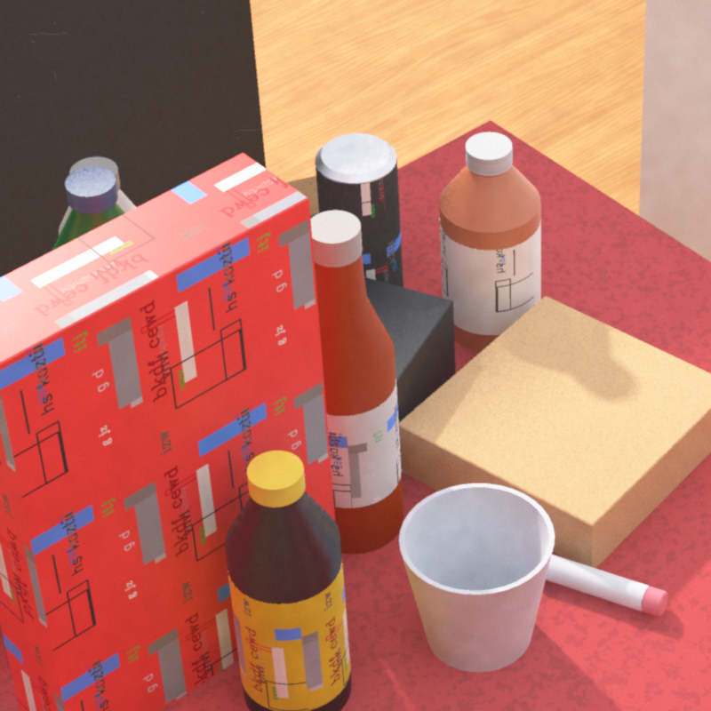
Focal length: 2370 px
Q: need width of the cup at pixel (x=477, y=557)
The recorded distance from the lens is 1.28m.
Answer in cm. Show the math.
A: Distance from the camera: about 128.0 cm (given)
Endpoints: (402, 558), (541, 592)
Size in pixels = sqrt((541 - 402)^2 + (592 - 558)^2) = 143 px
Actual size = distance from the camera * size in pixels / focal length = 128.0 * 143 / 2370 = 7.7 cm
